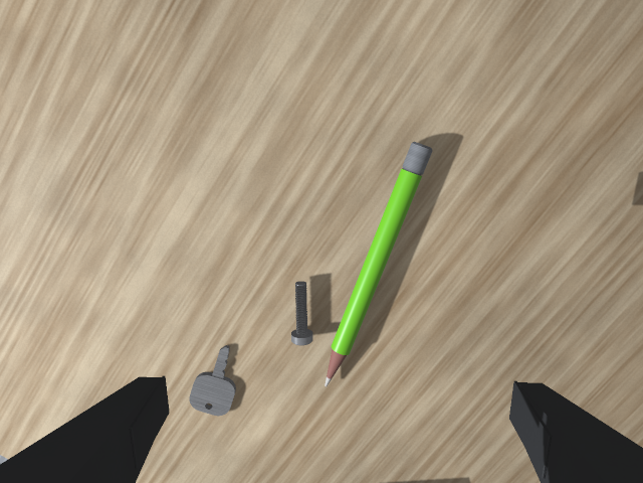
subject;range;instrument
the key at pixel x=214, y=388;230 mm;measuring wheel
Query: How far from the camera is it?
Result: 230 mm
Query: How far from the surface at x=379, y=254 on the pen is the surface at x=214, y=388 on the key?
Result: approx. 107 mm
